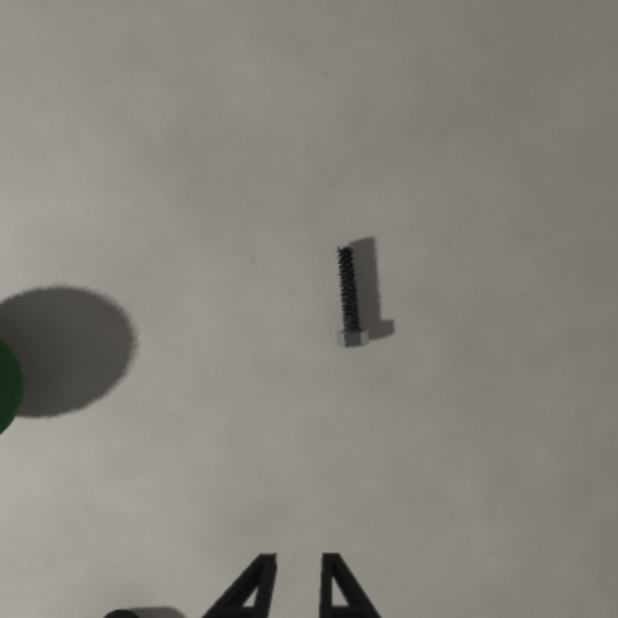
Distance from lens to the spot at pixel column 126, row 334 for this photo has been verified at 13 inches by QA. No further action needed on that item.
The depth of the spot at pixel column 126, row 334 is 13 inches.
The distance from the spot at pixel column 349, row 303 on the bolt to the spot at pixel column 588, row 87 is 5.9 inches.
